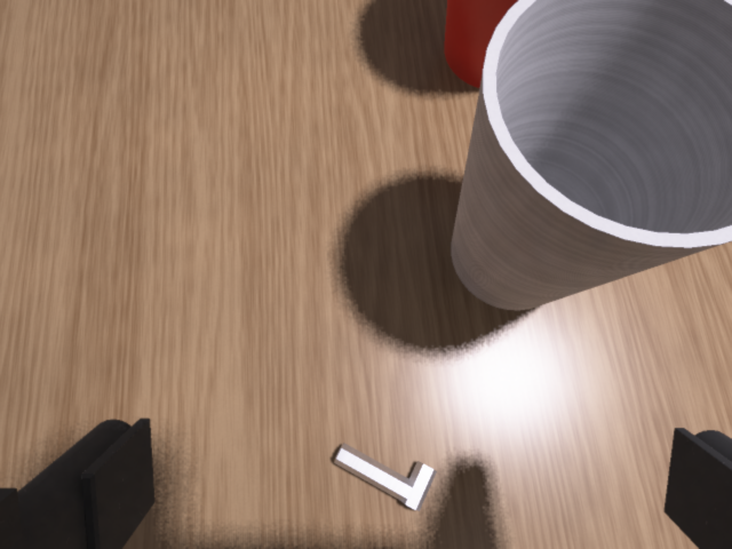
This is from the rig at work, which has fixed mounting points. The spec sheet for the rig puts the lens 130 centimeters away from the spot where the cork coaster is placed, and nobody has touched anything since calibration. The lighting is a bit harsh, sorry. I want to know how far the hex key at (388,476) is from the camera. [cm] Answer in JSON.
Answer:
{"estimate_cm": 17.6}
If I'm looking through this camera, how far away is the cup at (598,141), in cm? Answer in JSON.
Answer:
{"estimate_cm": 16.7}
